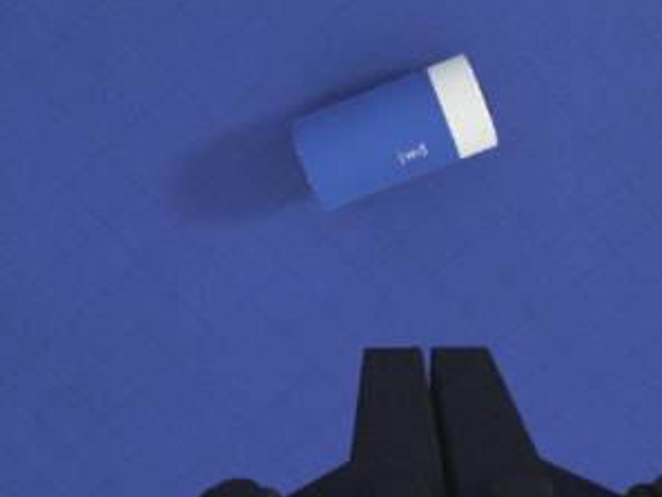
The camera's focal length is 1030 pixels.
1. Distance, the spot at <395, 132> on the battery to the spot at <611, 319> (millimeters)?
About 96 mm
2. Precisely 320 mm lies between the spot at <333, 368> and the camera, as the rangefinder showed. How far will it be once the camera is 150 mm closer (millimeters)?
170 mm
